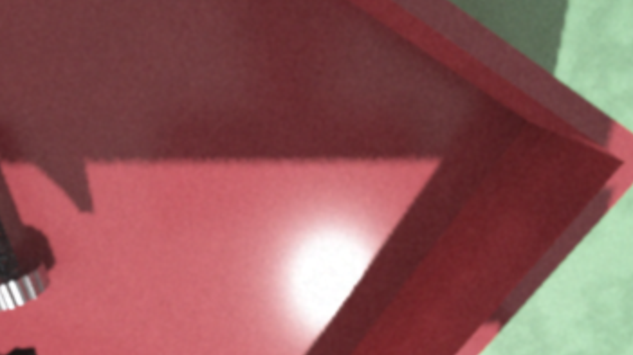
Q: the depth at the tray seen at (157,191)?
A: I'd say 133mm.
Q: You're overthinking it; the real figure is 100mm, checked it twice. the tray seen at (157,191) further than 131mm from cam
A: no
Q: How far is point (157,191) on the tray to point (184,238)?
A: I get 13mm.
